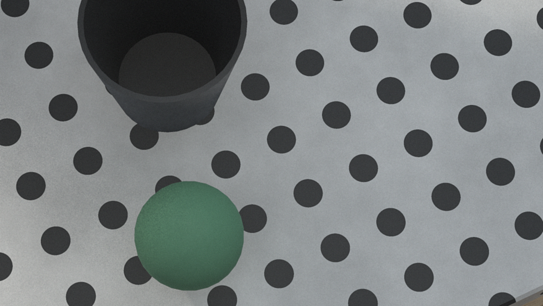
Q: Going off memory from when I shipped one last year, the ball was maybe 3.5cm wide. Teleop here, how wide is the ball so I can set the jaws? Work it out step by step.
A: Distance from the camera: about 88.1 cm
Edges: (134, 236), (243, 236)
Size in the image = 243 - 134 = 109 px
Focal length: about 1730 px
Actual size = distance from the camera * size in the image / focal length = 88.1 * 109 / 1730 = 5.6 cm
